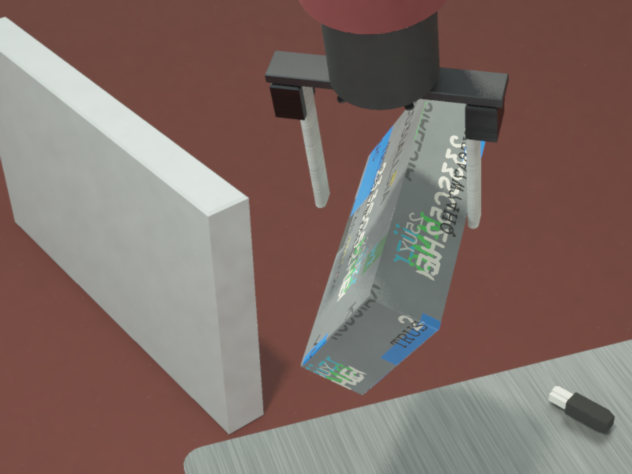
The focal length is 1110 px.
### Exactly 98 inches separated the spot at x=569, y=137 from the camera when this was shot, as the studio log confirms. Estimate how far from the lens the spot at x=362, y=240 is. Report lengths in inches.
That's 25.3 inches.

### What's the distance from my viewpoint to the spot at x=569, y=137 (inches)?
No need to estimate: it's 98 inches.

